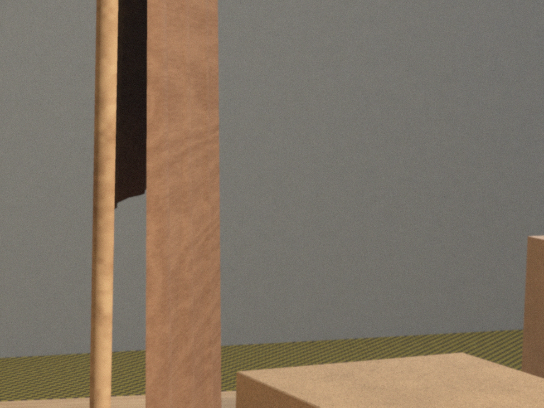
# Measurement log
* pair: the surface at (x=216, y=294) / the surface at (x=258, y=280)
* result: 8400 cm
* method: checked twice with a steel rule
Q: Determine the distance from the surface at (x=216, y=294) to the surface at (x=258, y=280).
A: About 383 cm, going by the photo. Is 8400 cm a typo?
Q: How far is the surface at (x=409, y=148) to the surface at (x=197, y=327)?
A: around 407.5 cm
